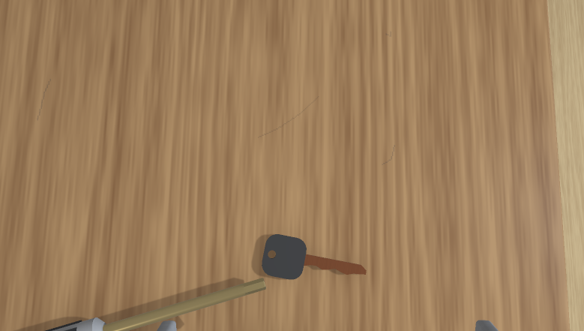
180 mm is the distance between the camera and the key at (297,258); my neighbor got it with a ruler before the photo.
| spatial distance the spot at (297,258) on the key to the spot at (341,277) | 20 mm. |
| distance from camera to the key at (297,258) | 180 mm. |
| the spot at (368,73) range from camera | 196 mm. |
